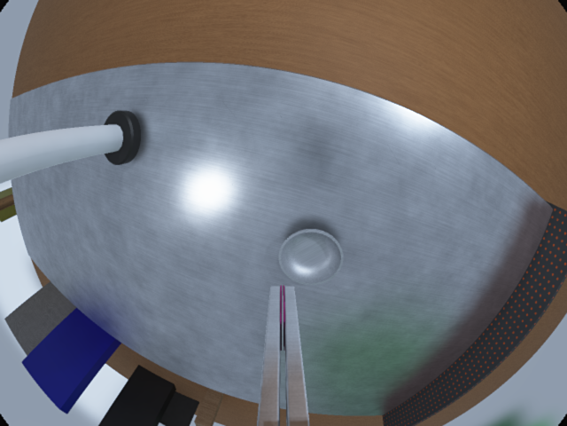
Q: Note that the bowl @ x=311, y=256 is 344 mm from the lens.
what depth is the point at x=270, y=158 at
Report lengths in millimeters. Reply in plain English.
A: The point at x=270, y=158 is at a depth of 305 mm.
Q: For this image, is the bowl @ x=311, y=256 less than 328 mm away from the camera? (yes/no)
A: no
